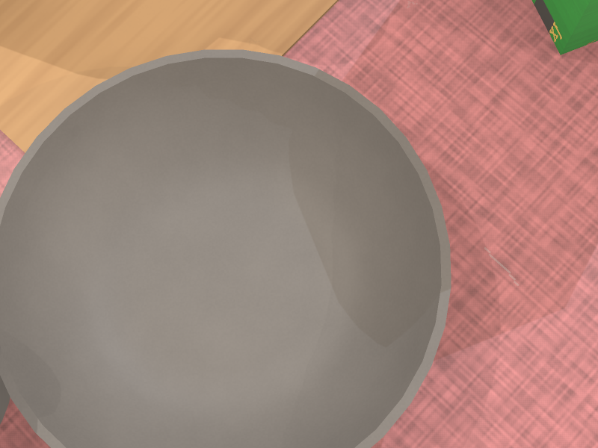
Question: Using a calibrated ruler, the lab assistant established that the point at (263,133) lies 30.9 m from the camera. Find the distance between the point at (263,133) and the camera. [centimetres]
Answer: 30.9 m can't be right. It looks like about 30.9 cm.

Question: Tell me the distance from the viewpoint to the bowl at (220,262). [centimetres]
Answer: 30.6 cm.

